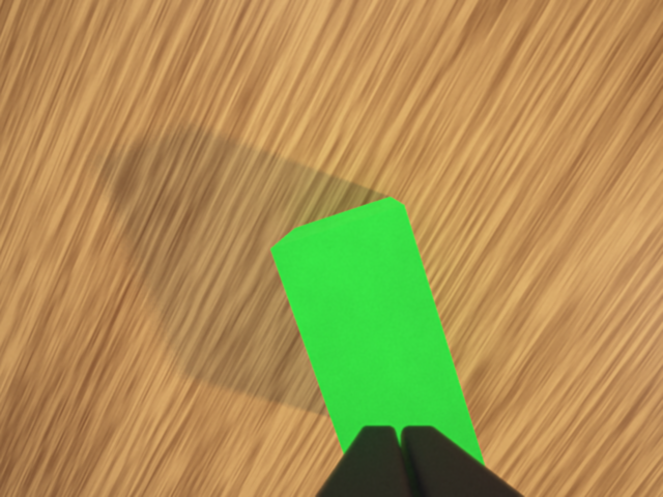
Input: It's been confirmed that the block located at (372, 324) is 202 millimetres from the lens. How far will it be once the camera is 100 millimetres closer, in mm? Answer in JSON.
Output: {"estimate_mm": 102}
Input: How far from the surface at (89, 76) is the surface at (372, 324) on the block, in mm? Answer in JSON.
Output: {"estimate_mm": 227}
